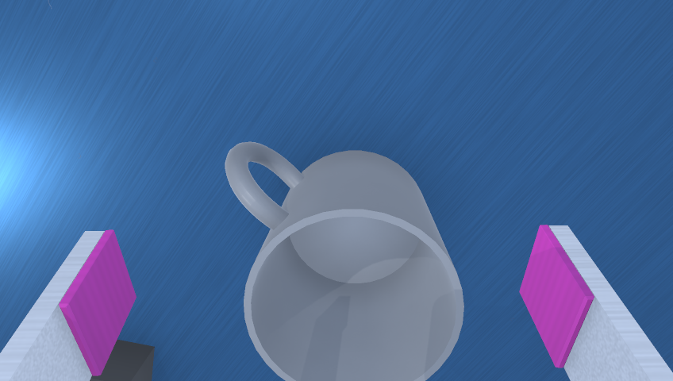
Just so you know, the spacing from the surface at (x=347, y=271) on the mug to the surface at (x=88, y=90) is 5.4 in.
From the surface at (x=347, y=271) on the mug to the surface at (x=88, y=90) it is 5.4 in.
